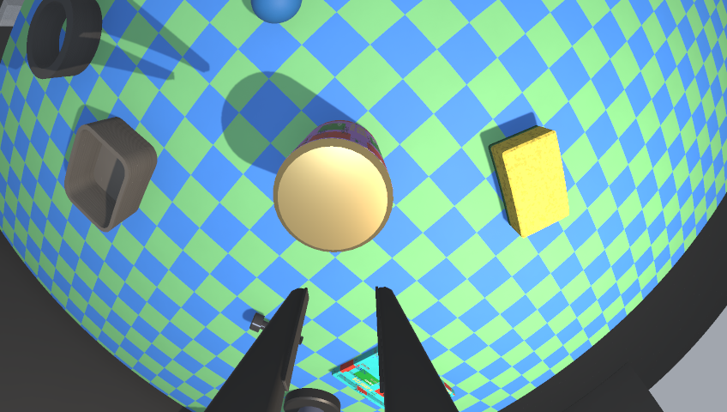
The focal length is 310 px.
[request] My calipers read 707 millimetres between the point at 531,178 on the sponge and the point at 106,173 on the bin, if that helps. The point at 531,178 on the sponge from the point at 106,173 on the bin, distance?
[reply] 707 millimetres
